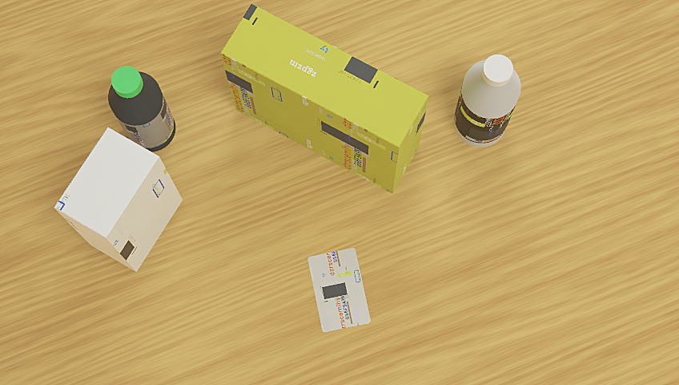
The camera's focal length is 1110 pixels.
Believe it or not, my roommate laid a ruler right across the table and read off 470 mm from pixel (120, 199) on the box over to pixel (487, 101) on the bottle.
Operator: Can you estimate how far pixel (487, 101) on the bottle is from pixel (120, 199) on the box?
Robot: 470 mm.
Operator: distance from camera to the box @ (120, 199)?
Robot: ~1325 mm.
